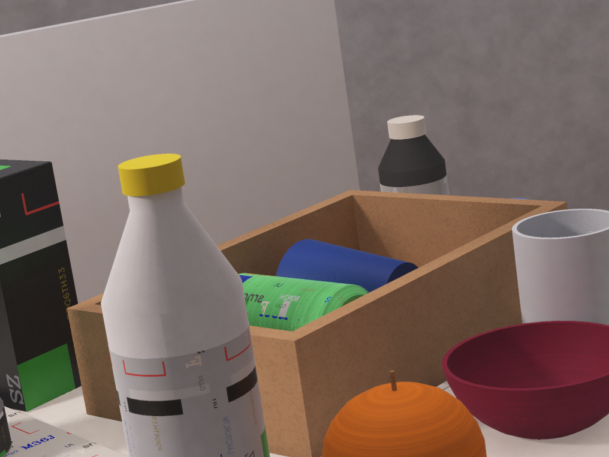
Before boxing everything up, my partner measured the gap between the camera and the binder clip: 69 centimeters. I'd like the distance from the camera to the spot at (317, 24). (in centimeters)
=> ~162.9 centimeters
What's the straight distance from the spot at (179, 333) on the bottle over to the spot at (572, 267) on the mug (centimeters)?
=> ~31.4 centimeters
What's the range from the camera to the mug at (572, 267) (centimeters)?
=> ~92.4 centimeters
